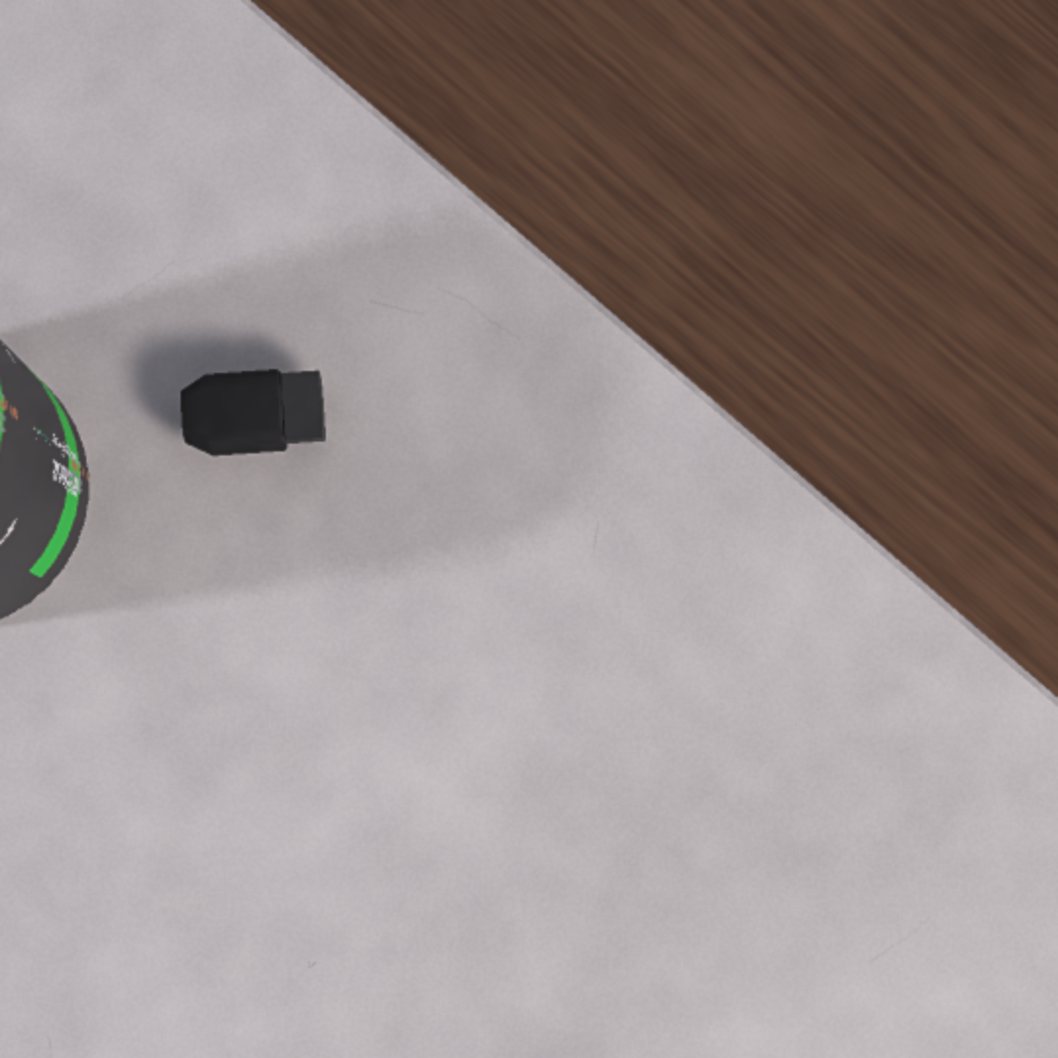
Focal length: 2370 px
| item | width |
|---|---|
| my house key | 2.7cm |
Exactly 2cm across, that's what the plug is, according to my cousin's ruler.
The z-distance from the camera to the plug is 59cm.
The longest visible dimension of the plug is 4cm.
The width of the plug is 2cm.
